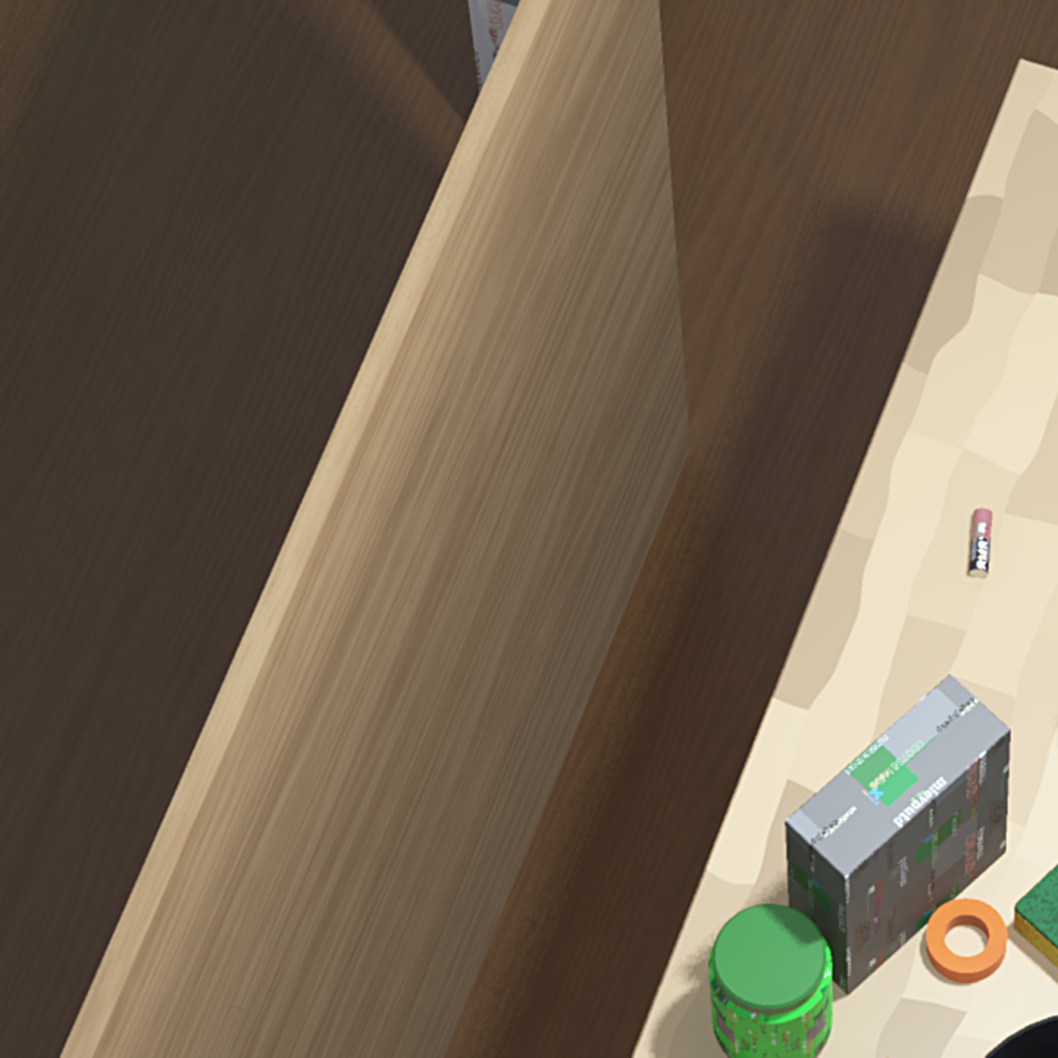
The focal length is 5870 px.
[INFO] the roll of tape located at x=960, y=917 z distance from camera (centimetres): 412
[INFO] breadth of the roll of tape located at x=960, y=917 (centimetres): 6
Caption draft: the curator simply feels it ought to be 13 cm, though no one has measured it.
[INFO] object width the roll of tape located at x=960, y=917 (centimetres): 6
